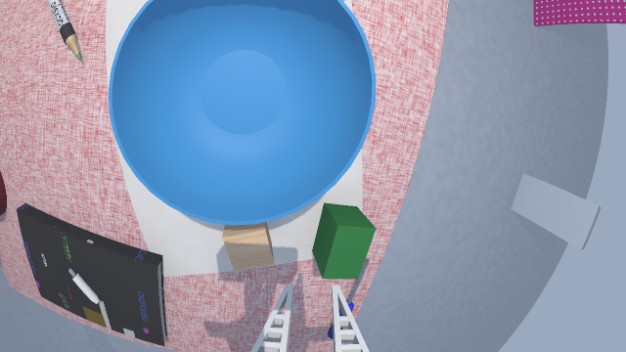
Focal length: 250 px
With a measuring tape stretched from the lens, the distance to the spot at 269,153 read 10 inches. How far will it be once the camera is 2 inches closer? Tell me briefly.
That comes to 8 inches.
